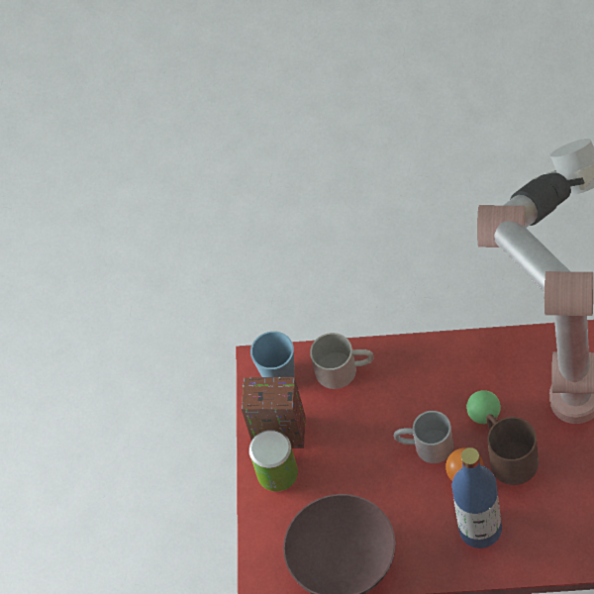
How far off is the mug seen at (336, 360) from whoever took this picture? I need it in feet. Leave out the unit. 15.2
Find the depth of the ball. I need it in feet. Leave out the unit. 14.7
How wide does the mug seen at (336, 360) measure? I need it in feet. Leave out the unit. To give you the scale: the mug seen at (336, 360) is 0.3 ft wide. 0.3
